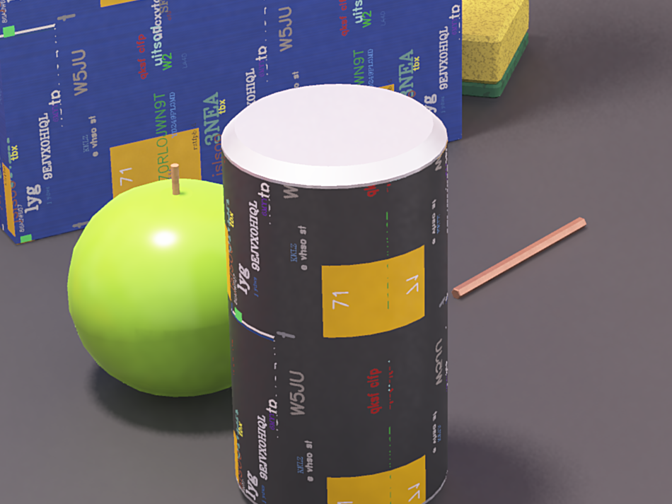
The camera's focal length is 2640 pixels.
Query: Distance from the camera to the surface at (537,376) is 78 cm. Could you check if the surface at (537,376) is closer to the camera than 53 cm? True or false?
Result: false
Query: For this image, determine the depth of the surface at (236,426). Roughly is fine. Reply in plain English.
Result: 71 cm from the camera.
